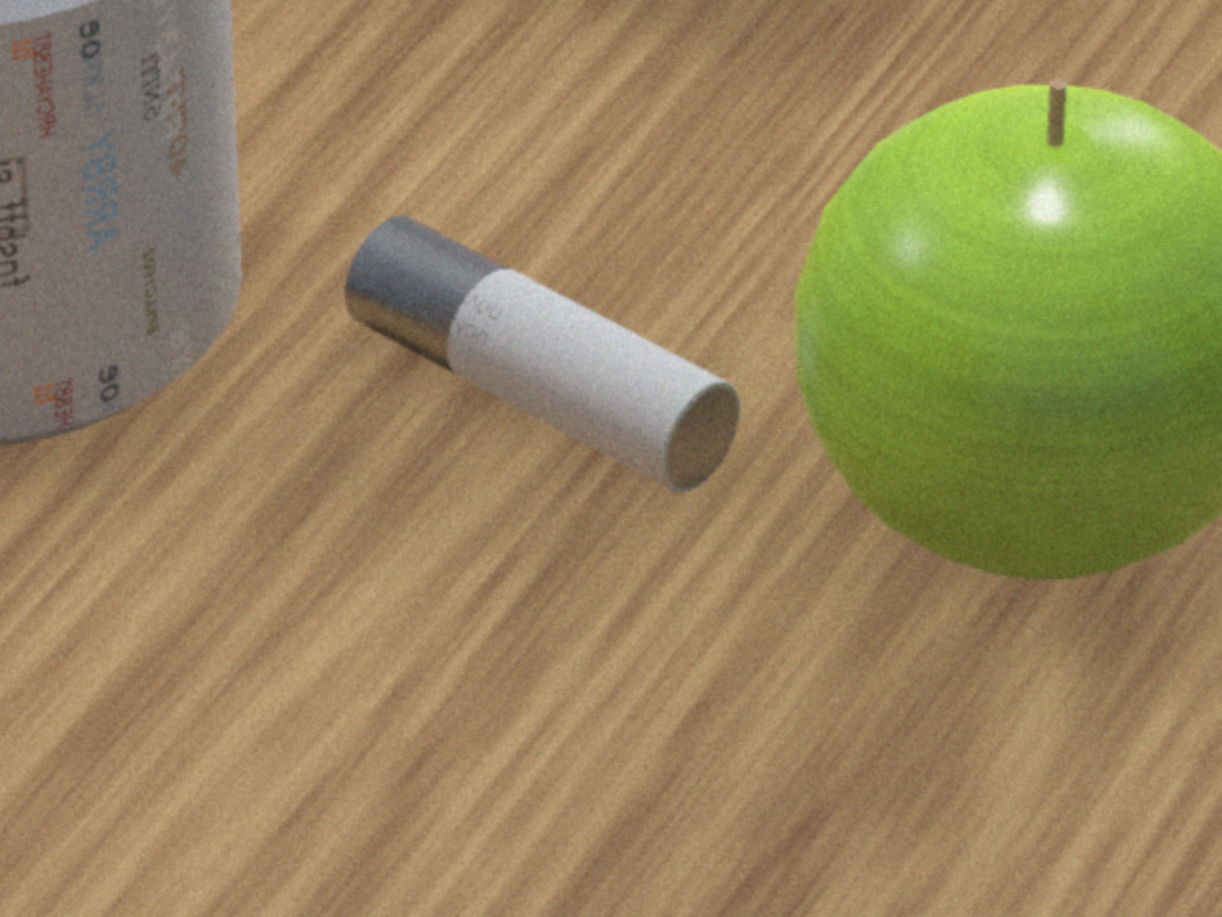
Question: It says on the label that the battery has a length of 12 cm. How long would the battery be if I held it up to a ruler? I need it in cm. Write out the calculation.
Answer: True span = 12.0 cm (given)
There's nothing to calculate: the length is 12.0 cm.
